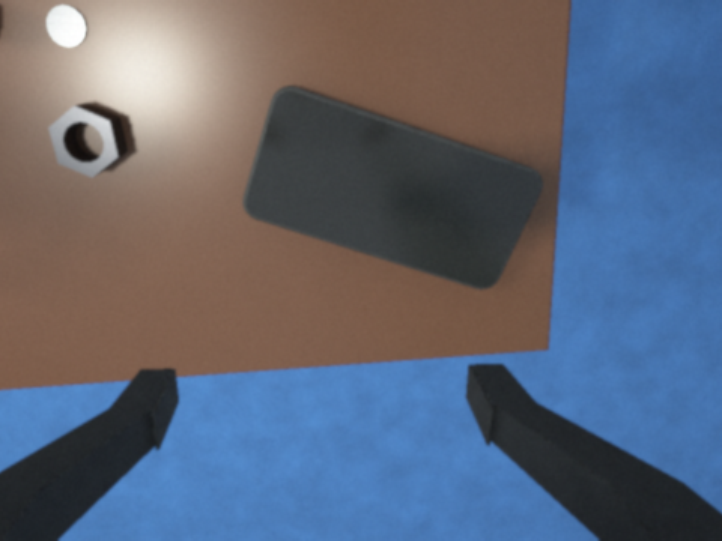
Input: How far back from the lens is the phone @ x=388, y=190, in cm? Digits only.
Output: 31.8
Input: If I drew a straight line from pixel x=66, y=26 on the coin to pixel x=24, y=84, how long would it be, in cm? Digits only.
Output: 4
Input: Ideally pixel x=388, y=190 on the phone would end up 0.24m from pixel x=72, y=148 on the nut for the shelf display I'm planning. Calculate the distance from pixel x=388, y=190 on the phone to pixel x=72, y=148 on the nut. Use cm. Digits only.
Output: 17.1
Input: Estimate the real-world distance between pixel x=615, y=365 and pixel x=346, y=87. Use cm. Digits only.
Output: 96.5
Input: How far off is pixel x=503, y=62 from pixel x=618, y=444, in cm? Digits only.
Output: 105.9
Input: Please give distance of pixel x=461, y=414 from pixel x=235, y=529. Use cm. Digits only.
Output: 53.2
